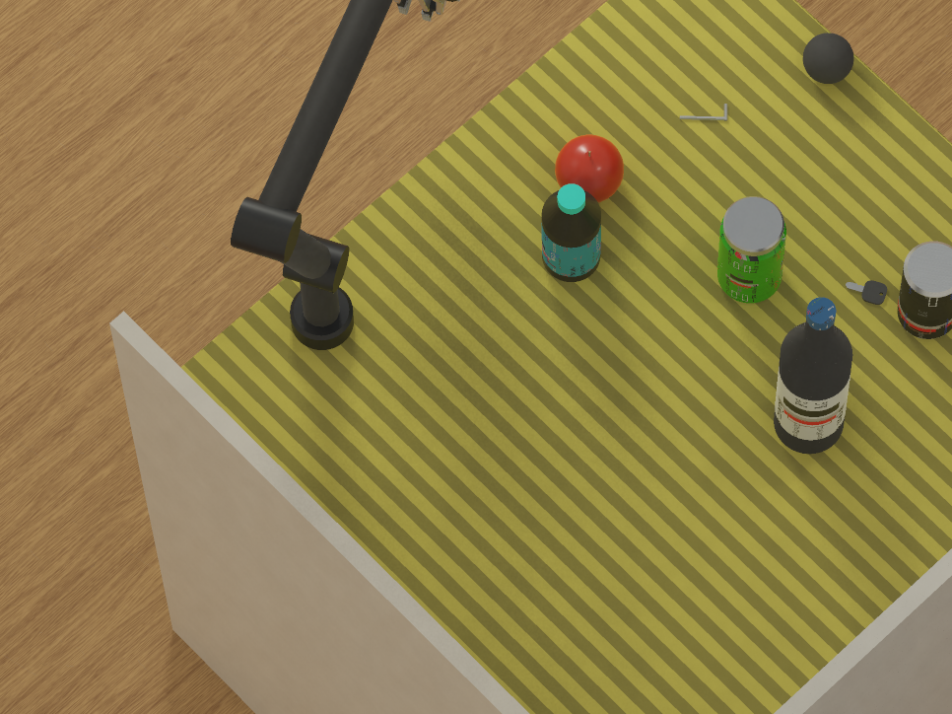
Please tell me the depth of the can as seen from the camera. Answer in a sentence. It's about 546 centimeters away.
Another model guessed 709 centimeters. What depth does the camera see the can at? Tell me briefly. Maybe 546 centimeters.
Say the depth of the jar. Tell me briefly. Approximately 546 centimeters.
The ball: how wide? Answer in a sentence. I'd say 6 centimeters.
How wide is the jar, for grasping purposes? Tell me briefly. Something like 7 centimeters.
